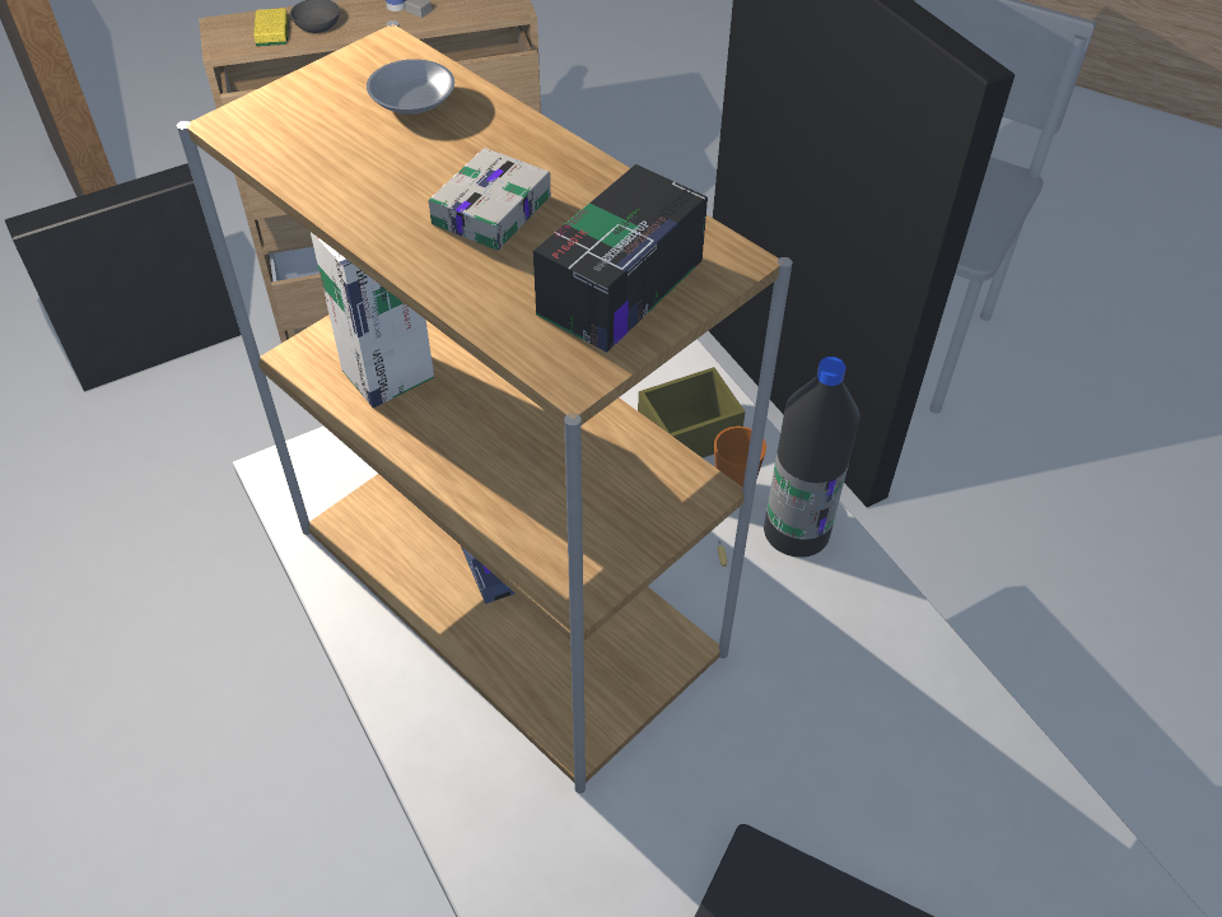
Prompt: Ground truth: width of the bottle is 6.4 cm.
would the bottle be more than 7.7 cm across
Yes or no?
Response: No

